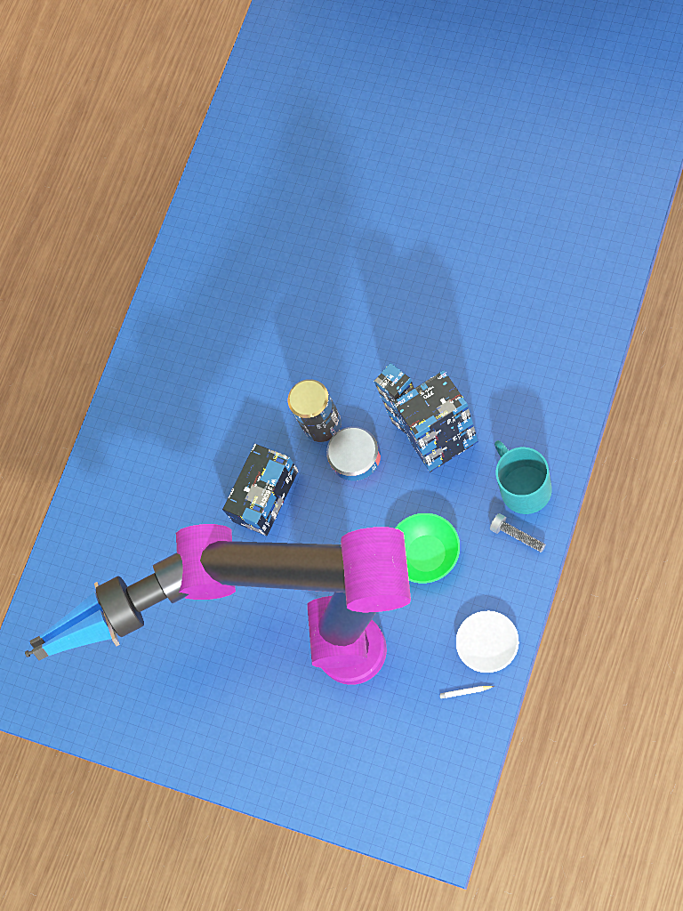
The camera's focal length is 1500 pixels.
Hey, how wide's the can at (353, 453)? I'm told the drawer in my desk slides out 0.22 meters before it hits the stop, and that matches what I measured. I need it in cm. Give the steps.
Depth ≈ 243.4 cm
Opposite edges: (331, 464), (376, 442)
Span in the image = sqrt((376 - 331)^2 + (464 - 442)^2) = 50 px
Real span = depth * span in the image / focal length = 243.4 * 50 / 1500 = 8.1 cm
